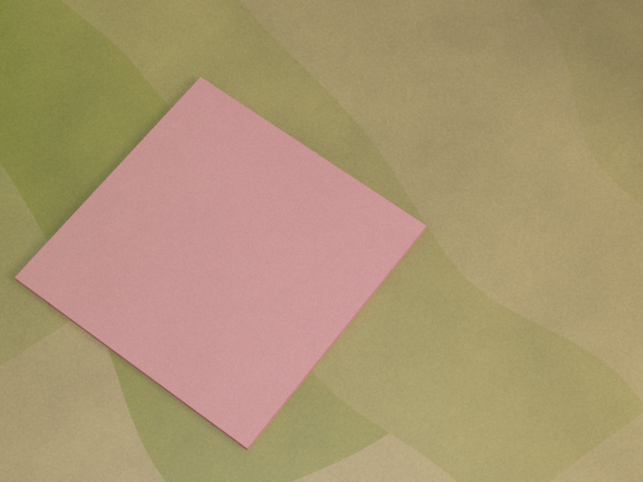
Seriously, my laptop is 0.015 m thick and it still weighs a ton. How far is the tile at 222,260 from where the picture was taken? ~0.405 m
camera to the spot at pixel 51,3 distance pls ~0.444 m
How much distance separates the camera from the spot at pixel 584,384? ~0.392 m
